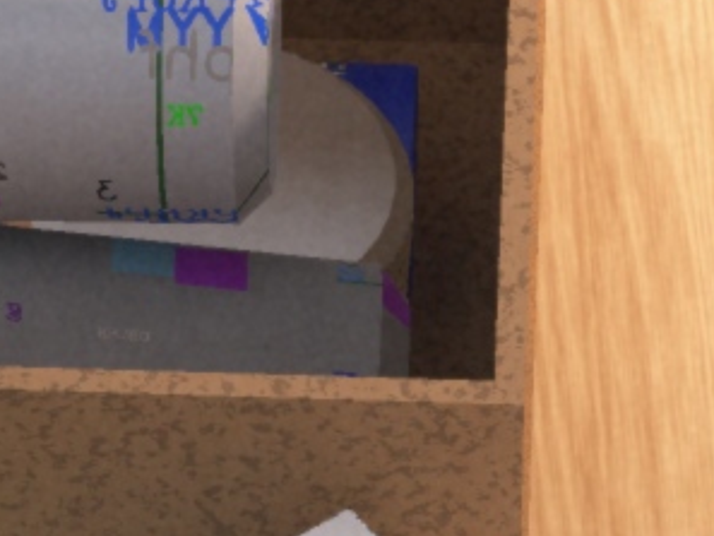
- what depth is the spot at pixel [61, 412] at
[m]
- approx. 1.41 metres
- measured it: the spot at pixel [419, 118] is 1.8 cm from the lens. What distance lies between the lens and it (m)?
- It looks closer to 1.75 metres, so I'd double-check that 1.8 cm.
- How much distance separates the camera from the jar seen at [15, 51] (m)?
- approx. 1.49 metres
